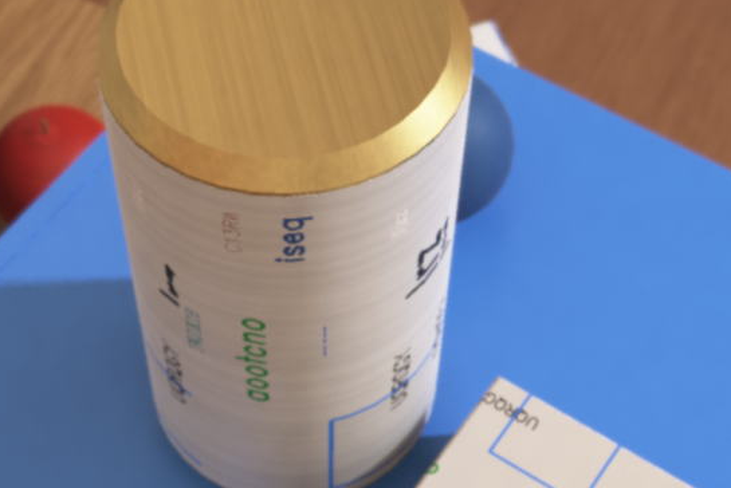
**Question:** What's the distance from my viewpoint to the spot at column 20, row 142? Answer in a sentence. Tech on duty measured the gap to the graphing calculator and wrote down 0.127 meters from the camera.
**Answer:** The camera is 0.852 meters from the spot at column 20, row 142.

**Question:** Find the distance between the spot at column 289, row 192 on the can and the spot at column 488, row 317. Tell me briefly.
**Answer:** Roughly 0.137 meters.

